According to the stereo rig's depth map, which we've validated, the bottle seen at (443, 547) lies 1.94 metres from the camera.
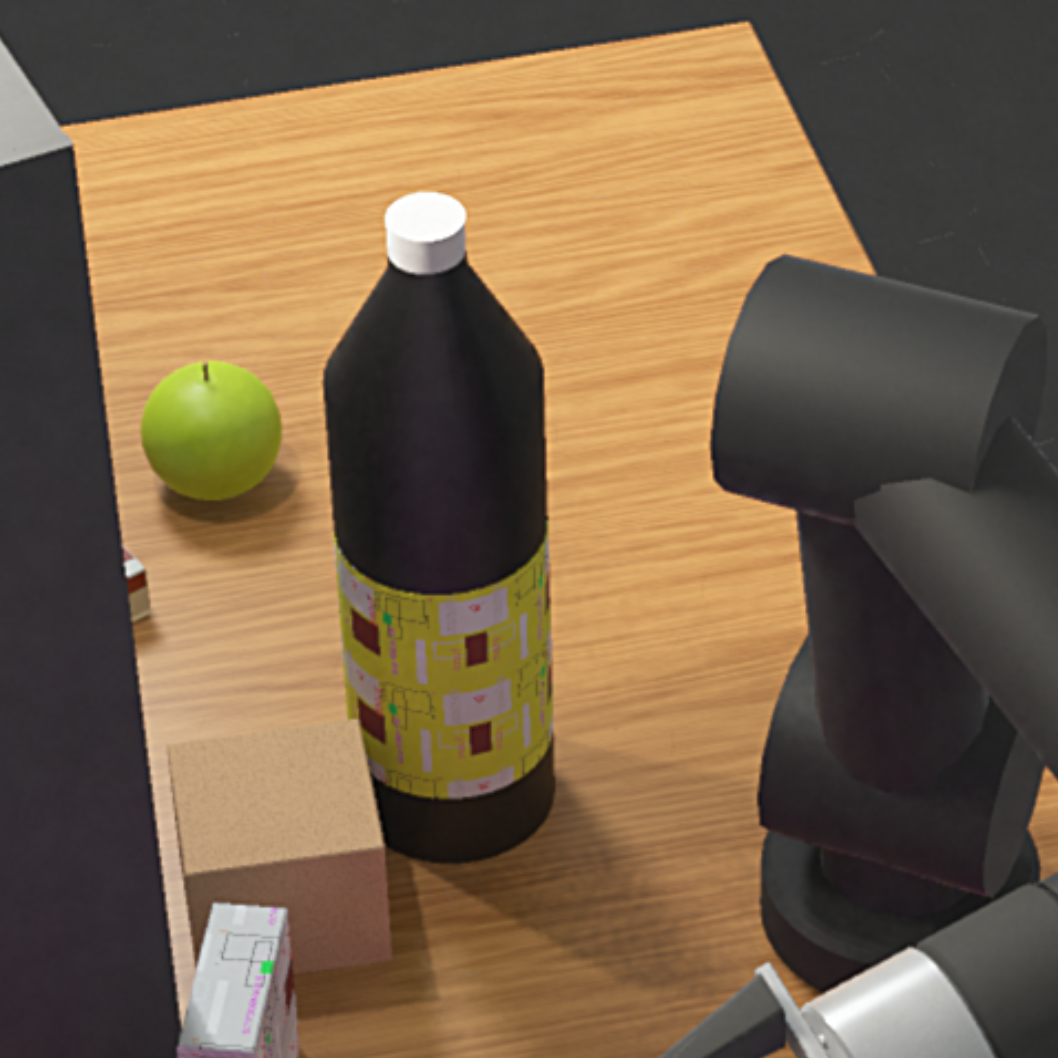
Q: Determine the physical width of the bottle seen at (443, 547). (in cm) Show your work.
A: Depth ≈ 194.0 cm (your figure)
Edges: (336, 532), (548, 523)
Size in the image = √((548 − 336)² + (532 − 523)²) = 212 px
Focal length ≈ 3810 px
Real size = depth × size in the image ÷ focal length = 194.0 × 212 ÷ 3810 = 10.8 cm
